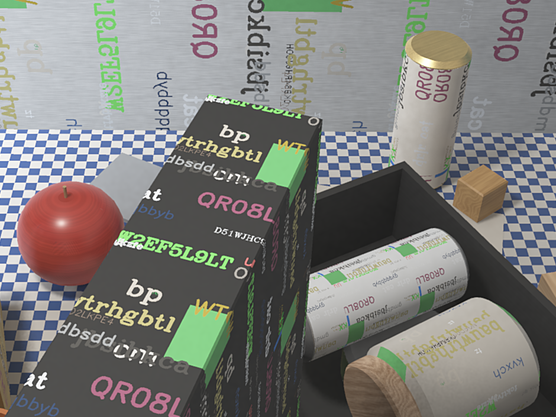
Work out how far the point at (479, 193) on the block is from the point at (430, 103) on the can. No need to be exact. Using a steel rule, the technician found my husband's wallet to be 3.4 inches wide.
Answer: ~3 inches
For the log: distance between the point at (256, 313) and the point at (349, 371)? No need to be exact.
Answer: ~9 inches
